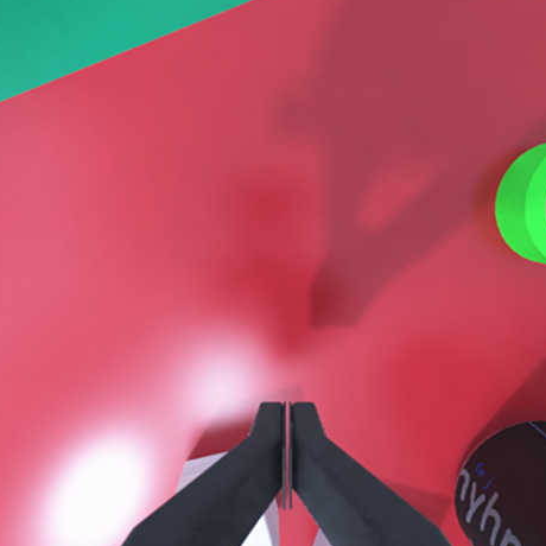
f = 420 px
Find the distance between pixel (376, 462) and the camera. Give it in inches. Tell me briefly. Around 6.9 in.
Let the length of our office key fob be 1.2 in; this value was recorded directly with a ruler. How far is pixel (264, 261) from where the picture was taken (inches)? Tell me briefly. It's 6.4 in away.
